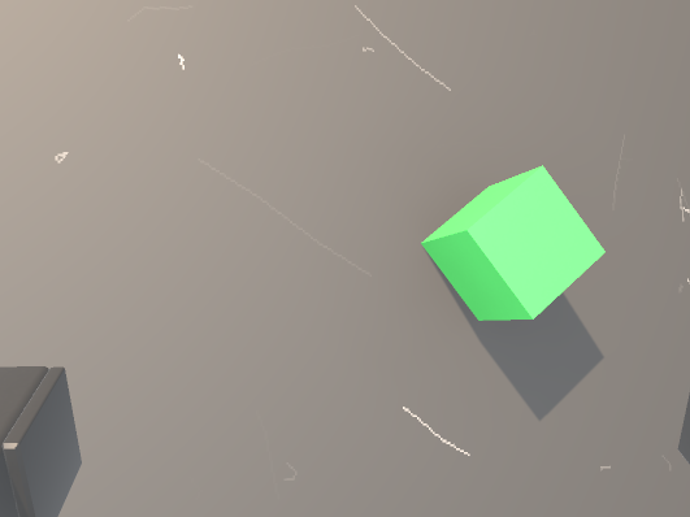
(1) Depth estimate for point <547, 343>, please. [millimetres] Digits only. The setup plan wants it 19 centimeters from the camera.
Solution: 201
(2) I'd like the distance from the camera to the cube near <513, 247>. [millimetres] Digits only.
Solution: 170
